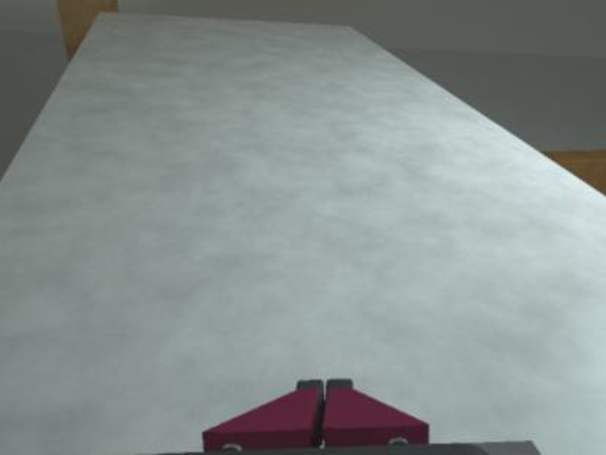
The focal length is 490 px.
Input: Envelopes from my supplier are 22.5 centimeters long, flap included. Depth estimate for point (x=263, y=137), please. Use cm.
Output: 71.9 centimeters or so.
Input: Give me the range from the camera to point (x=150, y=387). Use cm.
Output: Around 33 centimeters.
